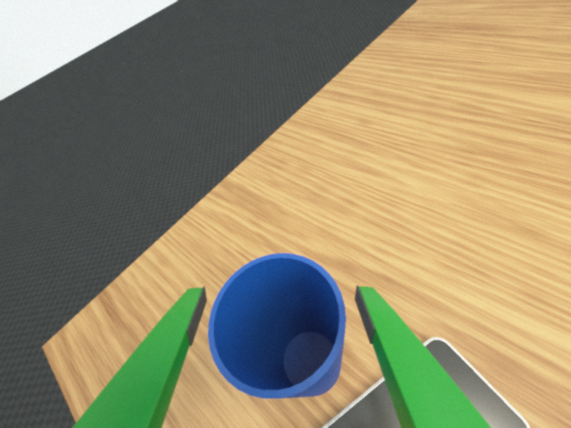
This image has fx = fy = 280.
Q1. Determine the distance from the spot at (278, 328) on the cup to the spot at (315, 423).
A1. 2.7 inches.

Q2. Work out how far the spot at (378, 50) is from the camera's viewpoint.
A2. 19.5 inches.

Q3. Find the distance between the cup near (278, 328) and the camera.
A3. 8.4 inches.

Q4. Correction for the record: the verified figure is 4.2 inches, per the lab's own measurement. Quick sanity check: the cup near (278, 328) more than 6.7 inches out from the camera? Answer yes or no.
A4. No.

